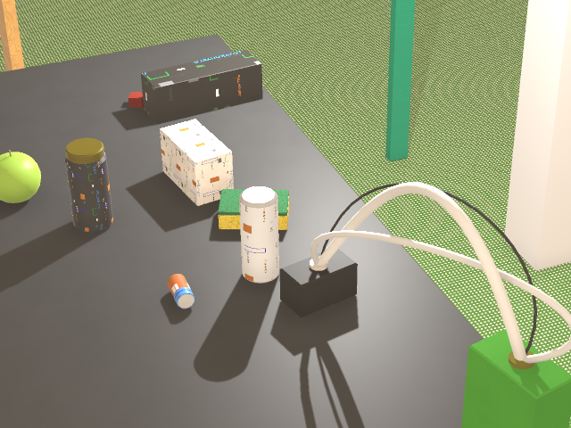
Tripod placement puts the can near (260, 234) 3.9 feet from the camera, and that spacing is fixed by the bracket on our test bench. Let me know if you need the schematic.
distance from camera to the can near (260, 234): 3.9 feet.
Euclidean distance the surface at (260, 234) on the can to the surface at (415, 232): 4.4 feet.
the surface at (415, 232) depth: 8.1 feet.
